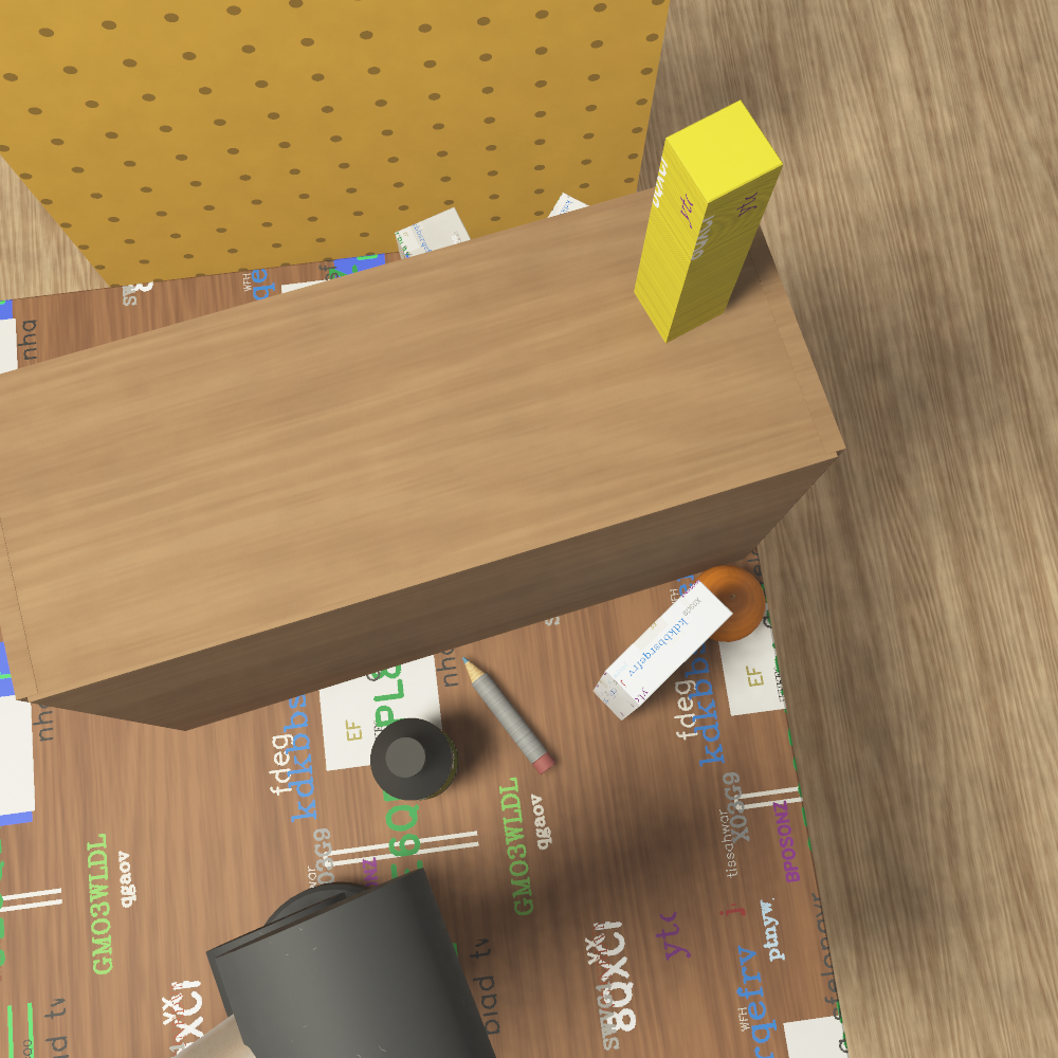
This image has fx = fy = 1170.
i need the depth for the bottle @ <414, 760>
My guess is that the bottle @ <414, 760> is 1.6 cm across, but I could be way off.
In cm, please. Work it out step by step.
Physical size ≈ 6.8 cm
Edge pixels: (370, 759), (457, 759)
Apparent size = 457 - 370 = 87 px
Depth = focal length · physical size / apparent size = 1170 · 6.8 / 87 = 91.4 cm
